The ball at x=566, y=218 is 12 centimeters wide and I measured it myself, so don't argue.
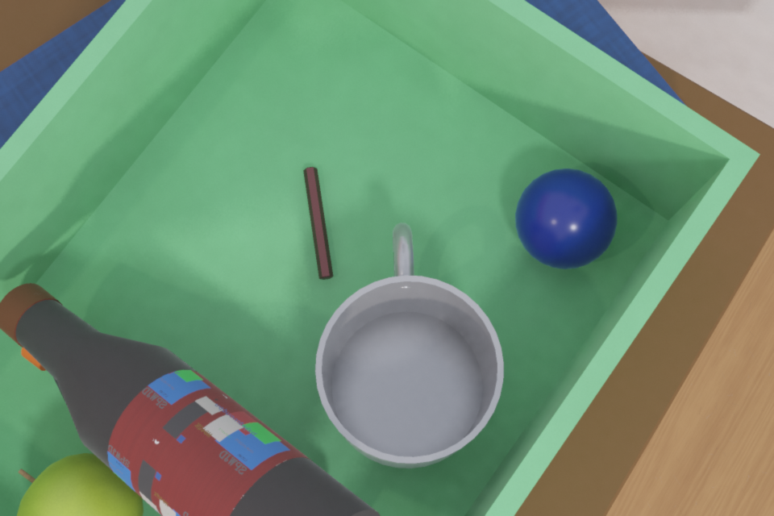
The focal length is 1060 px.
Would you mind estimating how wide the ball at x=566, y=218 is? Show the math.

True span ~ 12.0 cm (as stated)
There's nothing to calculate: the width is 12.0 cm.
